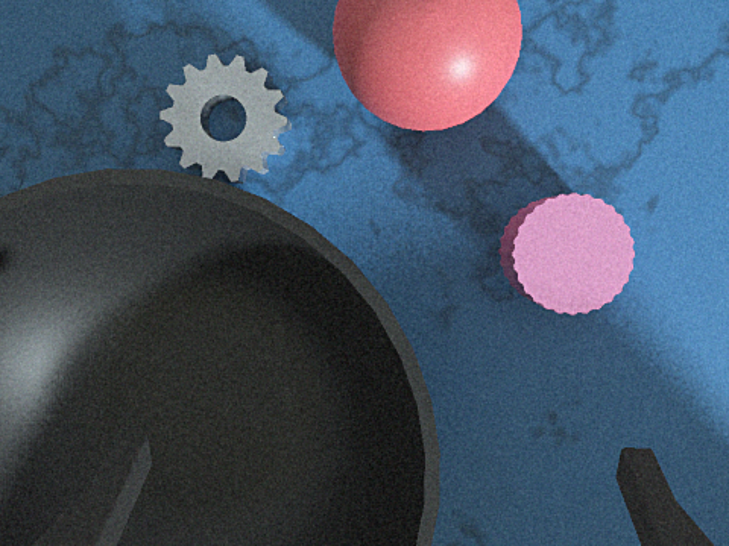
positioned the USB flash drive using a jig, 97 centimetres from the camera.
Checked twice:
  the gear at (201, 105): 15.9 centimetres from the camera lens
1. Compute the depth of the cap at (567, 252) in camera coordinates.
14.6 centimetres
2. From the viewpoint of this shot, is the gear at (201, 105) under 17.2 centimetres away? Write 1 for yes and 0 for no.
1
